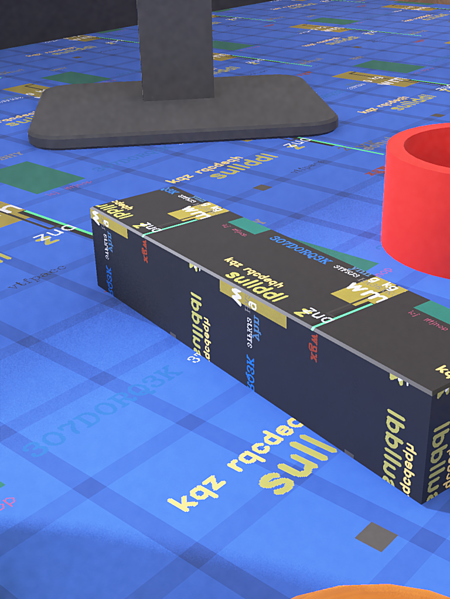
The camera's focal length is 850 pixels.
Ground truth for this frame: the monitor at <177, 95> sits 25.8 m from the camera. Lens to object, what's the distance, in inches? That 25.8 m doesn't fit this picture. I'd estimate 25.8 inches.
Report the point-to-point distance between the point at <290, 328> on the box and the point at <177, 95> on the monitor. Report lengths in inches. Roughly 16.8 inches in a straight line.
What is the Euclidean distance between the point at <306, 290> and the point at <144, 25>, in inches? Roughly 16.2 inches.
